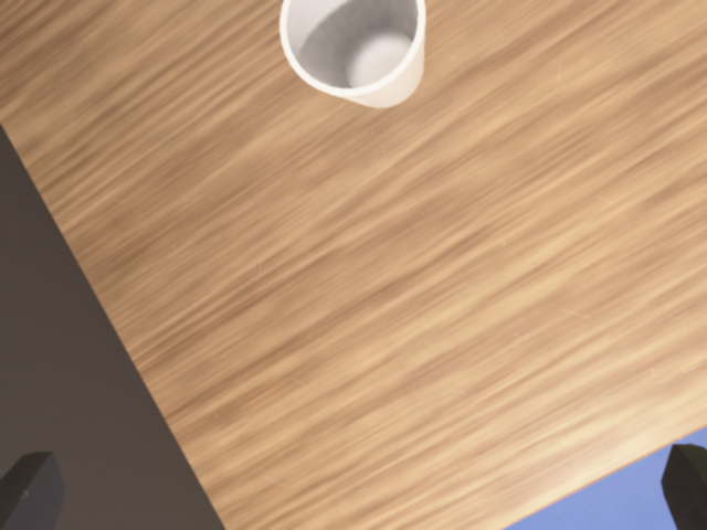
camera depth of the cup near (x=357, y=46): 378 mm
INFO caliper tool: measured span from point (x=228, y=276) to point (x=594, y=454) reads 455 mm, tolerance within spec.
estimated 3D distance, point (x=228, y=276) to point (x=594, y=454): 455 mm
